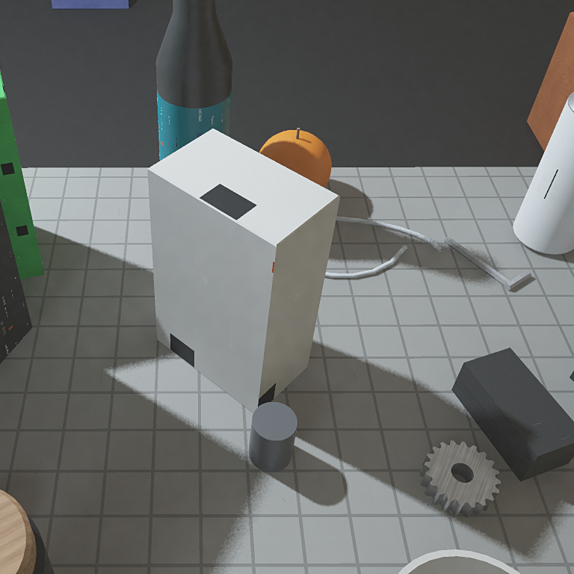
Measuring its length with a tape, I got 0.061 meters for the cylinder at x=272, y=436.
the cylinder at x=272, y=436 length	0.061 meters
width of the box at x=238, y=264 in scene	0.146 meters
